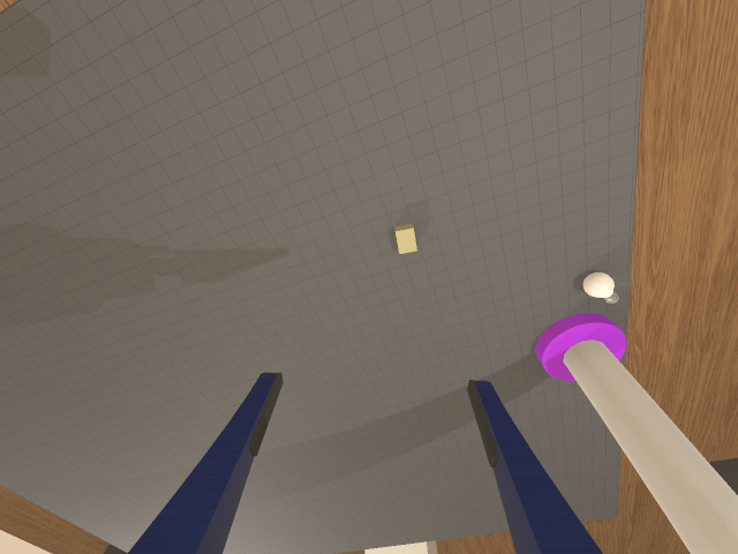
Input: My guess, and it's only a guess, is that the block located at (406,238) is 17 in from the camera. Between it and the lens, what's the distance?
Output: About 11.5 in
